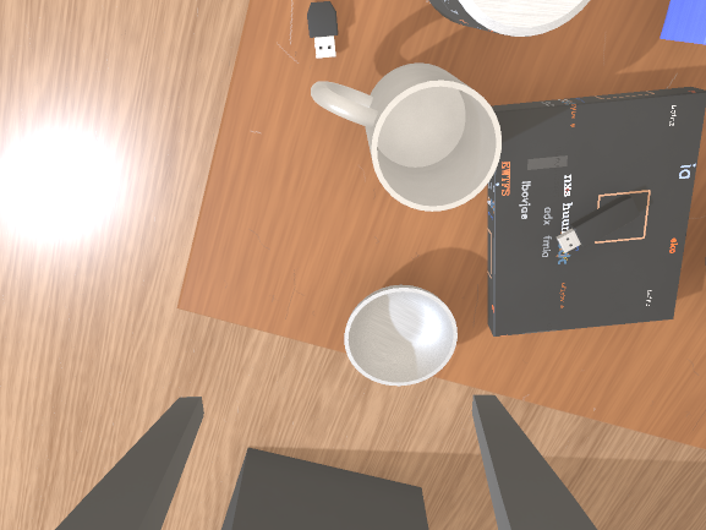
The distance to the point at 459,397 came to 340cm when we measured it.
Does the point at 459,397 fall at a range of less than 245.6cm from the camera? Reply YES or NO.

NO

